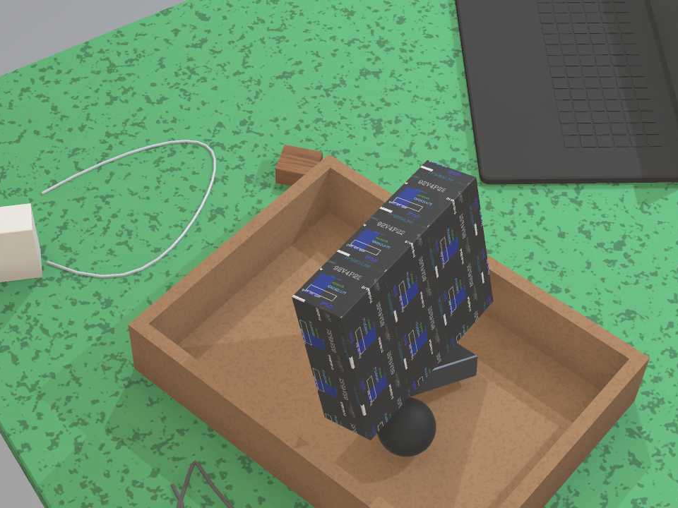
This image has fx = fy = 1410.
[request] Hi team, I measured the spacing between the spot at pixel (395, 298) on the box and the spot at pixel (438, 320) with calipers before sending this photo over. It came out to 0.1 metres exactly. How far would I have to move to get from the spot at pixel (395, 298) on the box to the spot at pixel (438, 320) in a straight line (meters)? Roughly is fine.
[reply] 0.1 metres
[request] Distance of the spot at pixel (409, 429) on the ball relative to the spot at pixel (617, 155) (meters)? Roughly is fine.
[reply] about 0.5 metres
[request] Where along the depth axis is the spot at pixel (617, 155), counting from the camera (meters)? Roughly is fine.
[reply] about 1.8 metres
